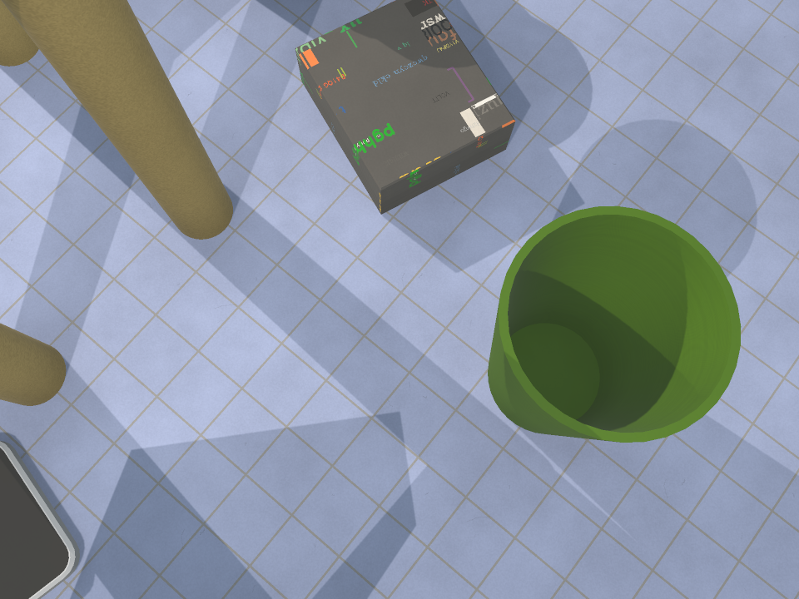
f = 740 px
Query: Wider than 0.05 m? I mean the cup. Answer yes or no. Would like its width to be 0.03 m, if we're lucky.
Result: yes
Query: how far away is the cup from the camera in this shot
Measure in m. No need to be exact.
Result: 0.32
